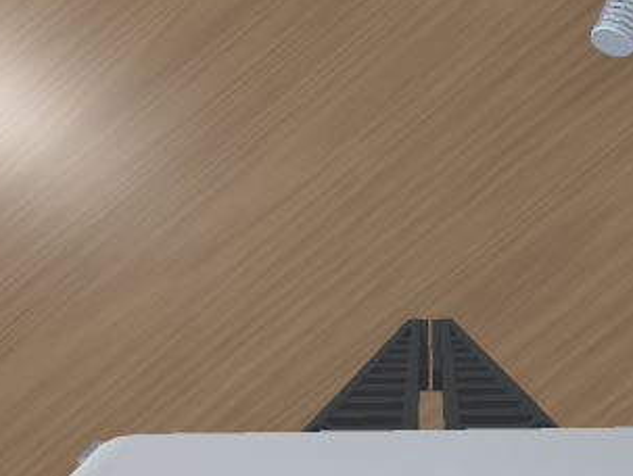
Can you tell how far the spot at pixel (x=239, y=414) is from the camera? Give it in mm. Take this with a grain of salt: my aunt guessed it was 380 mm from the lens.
About 283 mm from the camera.
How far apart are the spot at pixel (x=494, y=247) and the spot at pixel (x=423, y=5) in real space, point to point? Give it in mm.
It comes to 131 mm.
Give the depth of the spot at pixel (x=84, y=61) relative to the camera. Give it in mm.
Approximately 371 mm.
